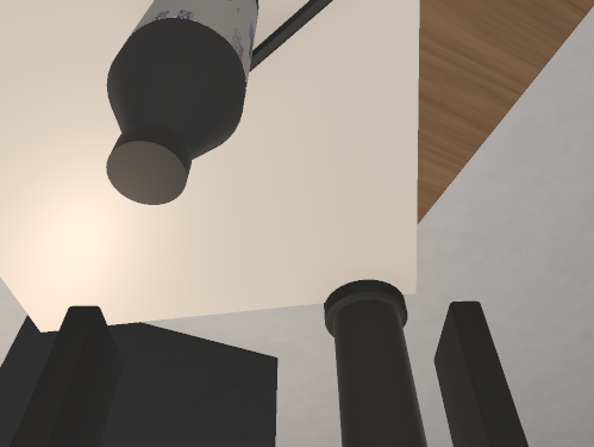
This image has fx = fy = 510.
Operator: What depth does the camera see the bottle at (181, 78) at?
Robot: 21.4 cm
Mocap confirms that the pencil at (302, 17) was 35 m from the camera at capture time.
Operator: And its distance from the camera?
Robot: It looks closer to 34.8 cm, so I'd double-check that 35 m.
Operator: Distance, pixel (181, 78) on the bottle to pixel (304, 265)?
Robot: 32.9 cm
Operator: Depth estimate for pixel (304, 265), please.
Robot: 52.2 cm
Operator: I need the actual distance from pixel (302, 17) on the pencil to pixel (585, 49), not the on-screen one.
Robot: 97.5 cm
